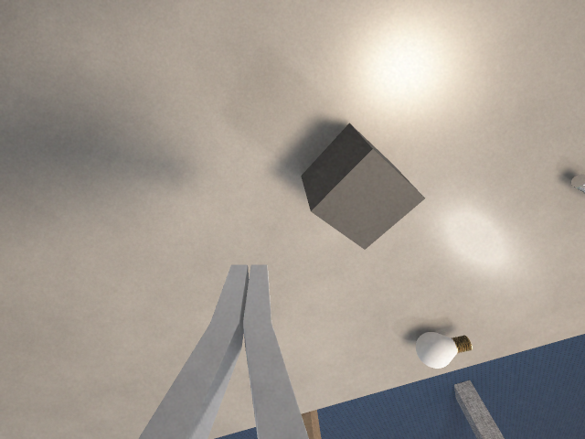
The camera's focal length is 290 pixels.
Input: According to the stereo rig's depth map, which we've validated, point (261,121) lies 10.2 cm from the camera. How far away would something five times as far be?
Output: 51 cm
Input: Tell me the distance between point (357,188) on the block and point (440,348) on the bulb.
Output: 12.8 cm
